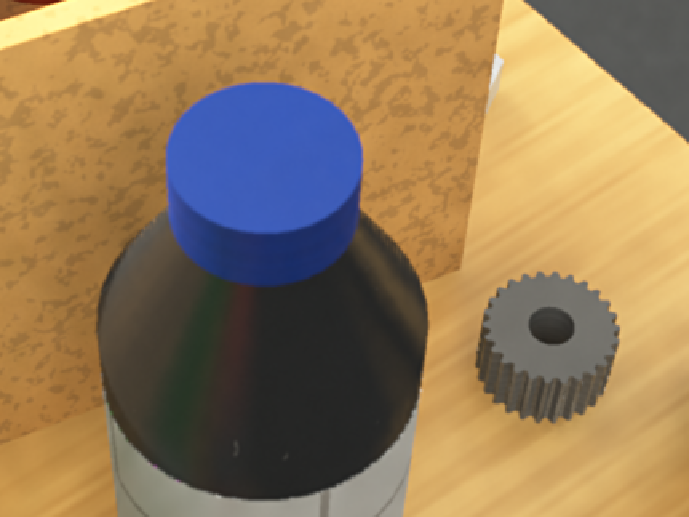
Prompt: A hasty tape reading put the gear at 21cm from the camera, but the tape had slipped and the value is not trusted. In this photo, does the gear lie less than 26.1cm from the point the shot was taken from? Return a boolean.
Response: False

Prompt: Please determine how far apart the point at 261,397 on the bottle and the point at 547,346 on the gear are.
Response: 13.1cm.

